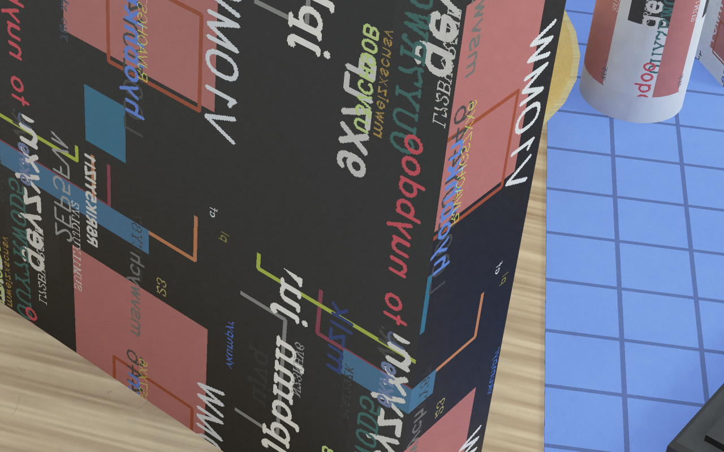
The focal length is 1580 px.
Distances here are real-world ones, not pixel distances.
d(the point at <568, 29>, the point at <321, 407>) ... 28.8 centimeters
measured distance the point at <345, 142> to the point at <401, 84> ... 3.3 centimeters
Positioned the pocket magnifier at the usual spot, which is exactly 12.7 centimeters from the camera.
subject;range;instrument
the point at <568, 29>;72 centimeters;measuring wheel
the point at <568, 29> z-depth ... 72 centimeters
